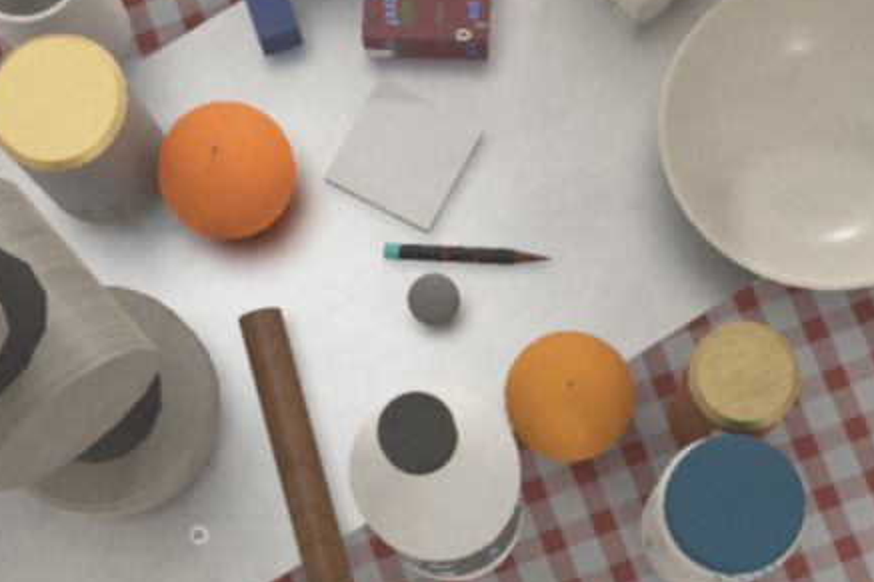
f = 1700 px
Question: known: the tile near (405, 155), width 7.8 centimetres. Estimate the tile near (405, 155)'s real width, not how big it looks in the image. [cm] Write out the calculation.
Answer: Physical size ≈ 7.8 cm (your figure)
So the width is 7.8 cm.
